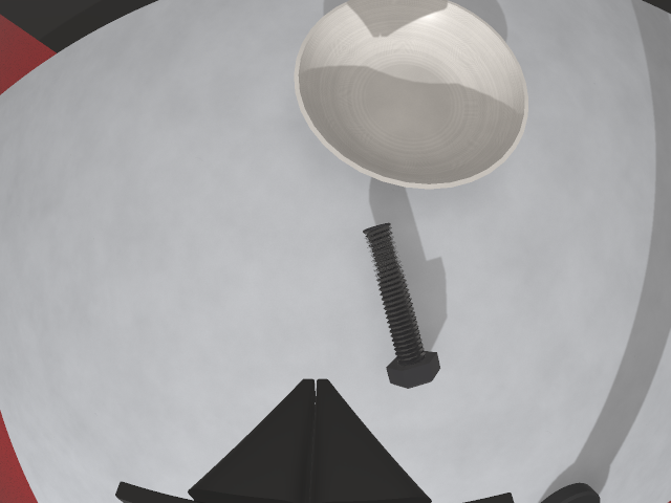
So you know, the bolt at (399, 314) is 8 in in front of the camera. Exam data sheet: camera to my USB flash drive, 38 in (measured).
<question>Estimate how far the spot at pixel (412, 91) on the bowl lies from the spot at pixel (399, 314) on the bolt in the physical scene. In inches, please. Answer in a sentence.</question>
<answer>In the real scene, the spot at pixel (399, 314) on the bolt and the spot at pixel (412, 91) on the bowl are separated by 7 in, point to point.</answer>
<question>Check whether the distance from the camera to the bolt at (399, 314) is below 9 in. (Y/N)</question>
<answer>Y</answer>
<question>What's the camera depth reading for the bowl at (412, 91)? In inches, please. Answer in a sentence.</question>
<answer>Measured from the camera, the bowl at (412, 91) is 9 in away.</answer>
